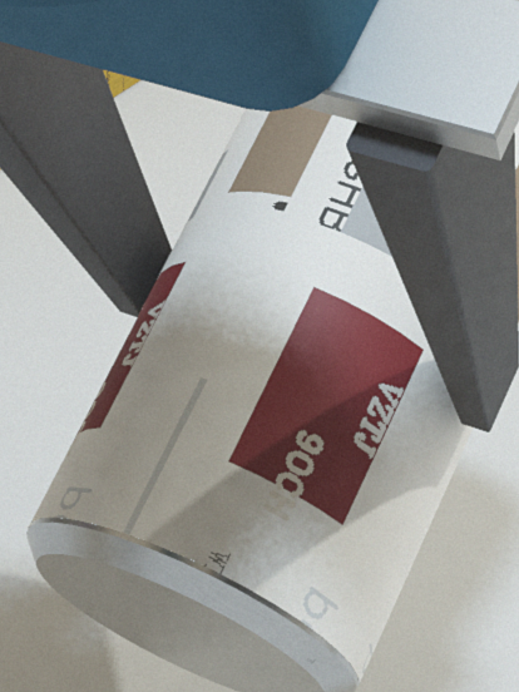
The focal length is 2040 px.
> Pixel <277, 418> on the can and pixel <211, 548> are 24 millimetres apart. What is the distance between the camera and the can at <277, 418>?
About 325 millimetres.
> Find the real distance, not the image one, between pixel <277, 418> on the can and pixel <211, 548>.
24 millimetres.
